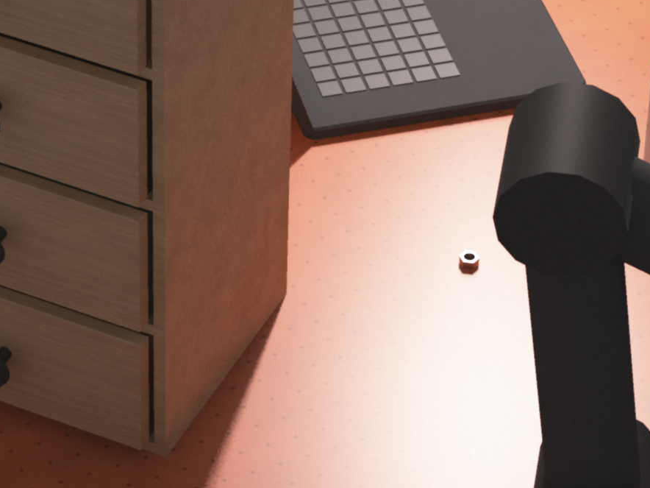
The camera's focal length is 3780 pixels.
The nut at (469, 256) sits 279 cm from the camera.
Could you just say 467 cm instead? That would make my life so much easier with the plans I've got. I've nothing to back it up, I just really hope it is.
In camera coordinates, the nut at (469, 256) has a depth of 279 cm.
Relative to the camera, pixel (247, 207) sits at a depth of 263 cm.
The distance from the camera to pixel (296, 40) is 297 cm.
